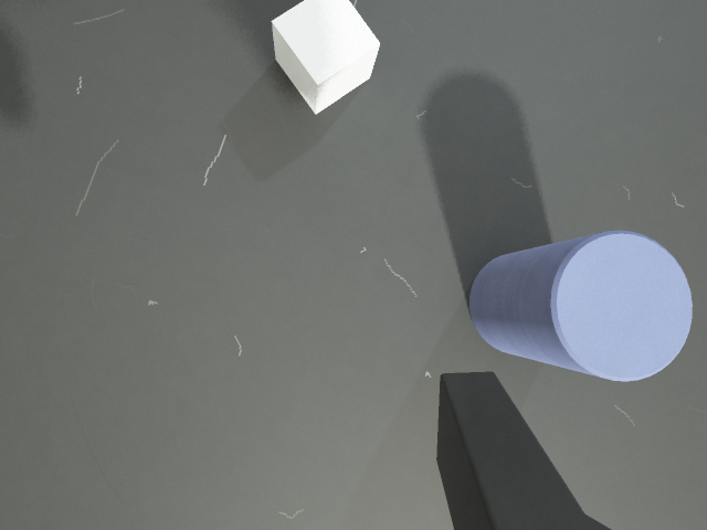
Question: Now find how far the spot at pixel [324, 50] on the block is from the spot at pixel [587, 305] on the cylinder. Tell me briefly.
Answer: Just about 11.1 cm.

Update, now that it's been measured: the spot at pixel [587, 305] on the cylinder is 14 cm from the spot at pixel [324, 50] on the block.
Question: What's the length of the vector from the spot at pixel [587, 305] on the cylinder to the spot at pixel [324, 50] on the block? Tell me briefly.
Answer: 14 cm

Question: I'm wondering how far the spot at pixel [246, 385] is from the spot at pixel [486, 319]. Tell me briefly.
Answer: It comes to 11 cm.

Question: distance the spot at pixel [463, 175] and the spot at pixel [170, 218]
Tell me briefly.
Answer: I get 13.8 cm.

